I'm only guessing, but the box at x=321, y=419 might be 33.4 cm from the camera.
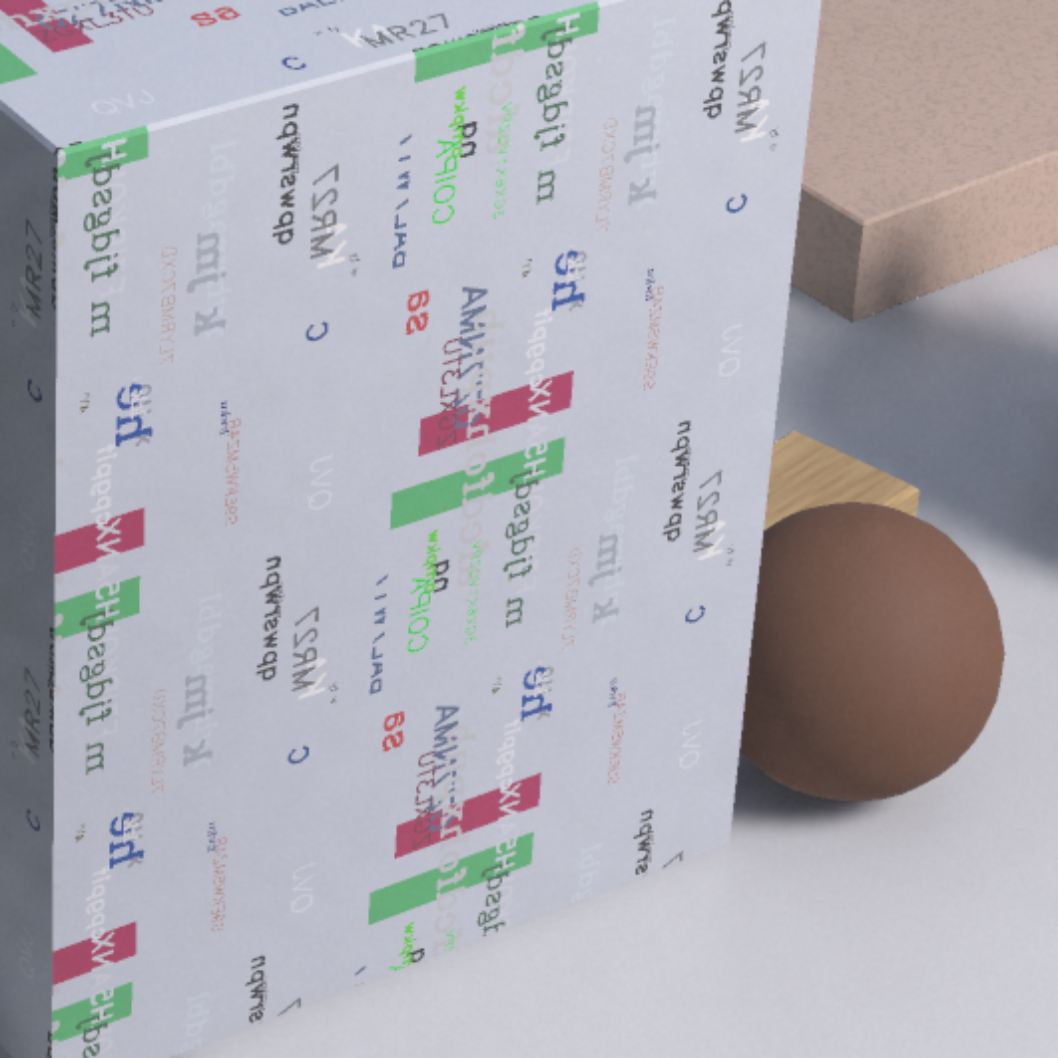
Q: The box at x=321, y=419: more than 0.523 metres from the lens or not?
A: yep
